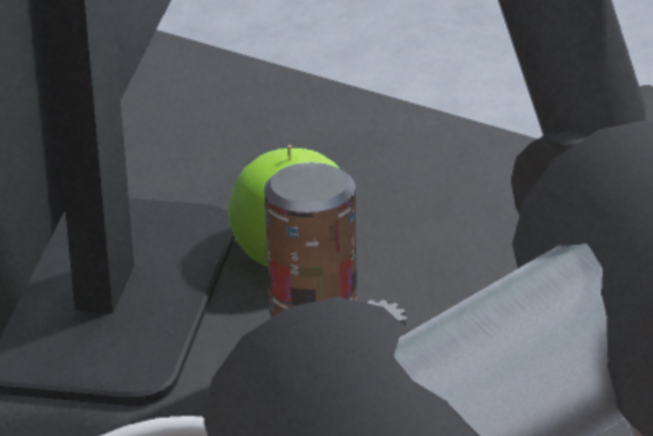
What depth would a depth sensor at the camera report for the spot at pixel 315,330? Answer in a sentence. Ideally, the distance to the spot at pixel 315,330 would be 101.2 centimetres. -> The spot at pixel 315,330 is at a depth of 98 centimetres.
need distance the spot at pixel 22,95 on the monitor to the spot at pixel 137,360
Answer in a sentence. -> A string stretched from the spot at pixel 22,95 on the monitor to the spot at pixel 137,360 would measure 19.2 centimetres.
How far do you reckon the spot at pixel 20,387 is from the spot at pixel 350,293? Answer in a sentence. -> Between the spot at pixel 20,387 and the spot at pixel 350,293, the distance is 20.9 centimetres.
